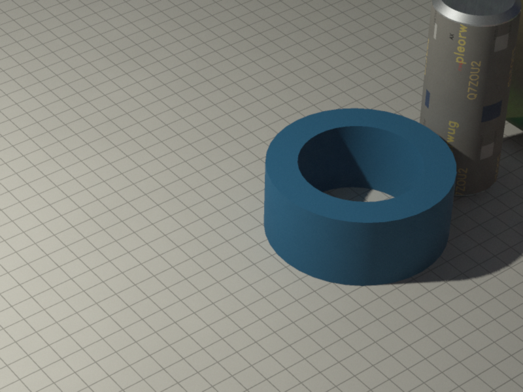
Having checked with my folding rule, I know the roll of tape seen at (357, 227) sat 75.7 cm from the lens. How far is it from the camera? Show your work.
Distance from the camera = 75.7 cm (as stated)
There's nothing to calculate: the depth is 75.7 cm.
